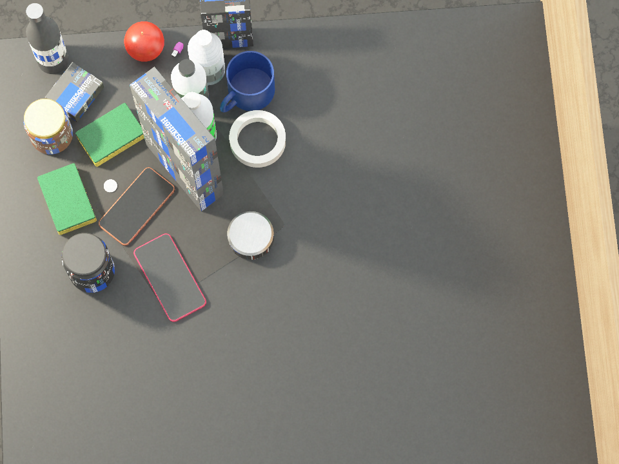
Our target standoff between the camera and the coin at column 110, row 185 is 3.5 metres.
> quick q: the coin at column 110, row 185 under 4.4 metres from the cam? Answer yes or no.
yes
